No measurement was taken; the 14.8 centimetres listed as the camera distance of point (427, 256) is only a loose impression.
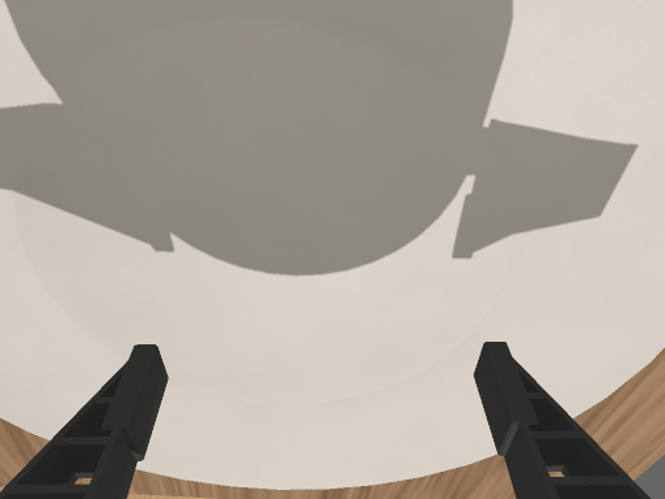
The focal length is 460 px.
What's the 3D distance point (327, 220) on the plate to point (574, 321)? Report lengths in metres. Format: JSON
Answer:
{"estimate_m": 0.09}
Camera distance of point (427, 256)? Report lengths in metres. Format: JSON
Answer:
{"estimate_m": 0.147}
